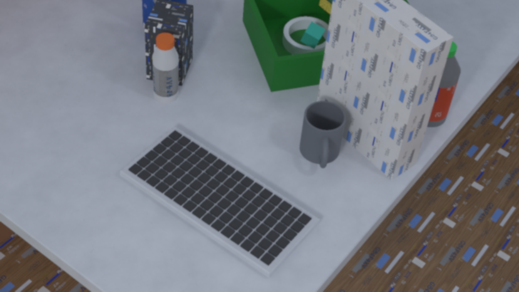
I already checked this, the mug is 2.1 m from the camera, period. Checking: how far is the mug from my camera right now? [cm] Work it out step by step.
Depth ≈ 210.0 cm (from the question)
Answer: 210.0 cm
